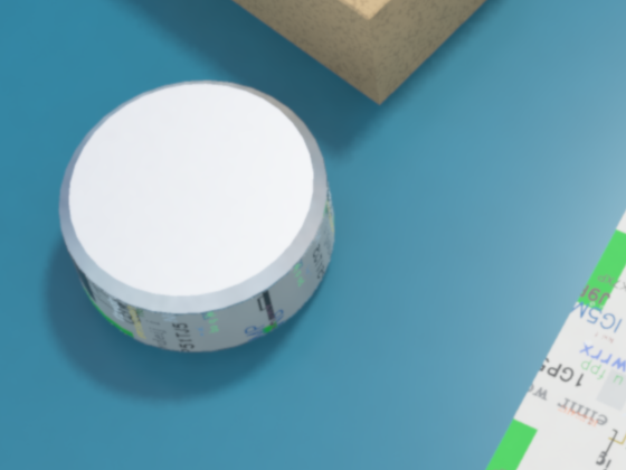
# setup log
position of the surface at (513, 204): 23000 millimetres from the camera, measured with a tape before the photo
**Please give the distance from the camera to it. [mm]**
23000 millimetres can't be right. It looks like about 699 millimetres.

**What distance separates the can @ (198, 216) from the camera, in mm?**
668 millimetres

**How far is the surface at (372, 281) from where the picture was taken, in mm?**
690 millimetres

